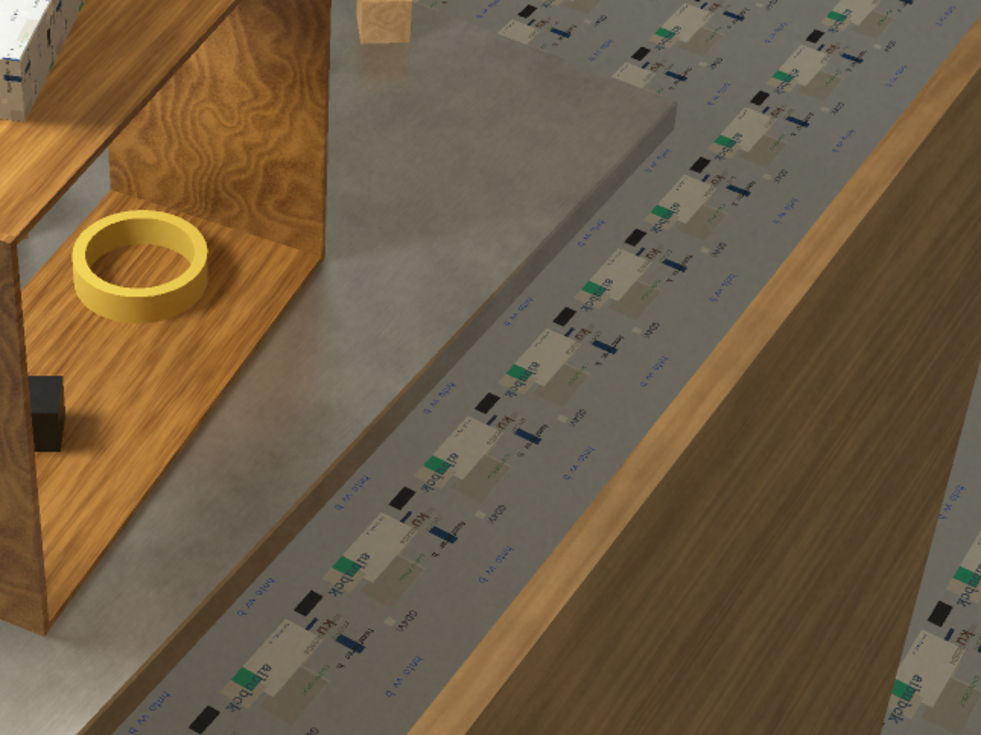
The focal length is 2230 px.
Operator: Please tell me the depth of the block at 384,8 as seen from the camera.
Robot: Approx. 1.79 meters
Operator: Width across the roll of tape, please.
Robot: Approx. 0.09 meters
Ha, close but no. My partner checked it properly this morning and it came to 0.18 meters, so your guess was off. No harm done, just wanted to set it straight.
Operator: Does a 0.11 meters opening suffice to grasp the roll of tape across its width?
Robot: No
